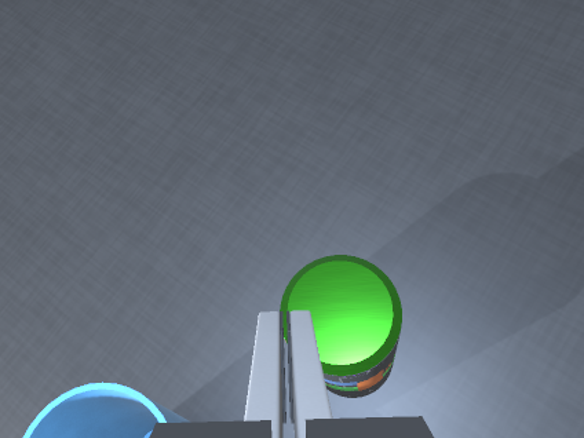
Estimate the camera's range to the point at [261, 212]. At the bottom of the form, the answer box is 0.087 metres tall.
0.412 metres or so.

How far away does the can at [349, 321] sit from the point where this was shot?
0.241 metres, roughly.

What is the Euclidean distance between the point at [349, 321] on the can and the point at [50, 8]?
I get 0.441 metres.

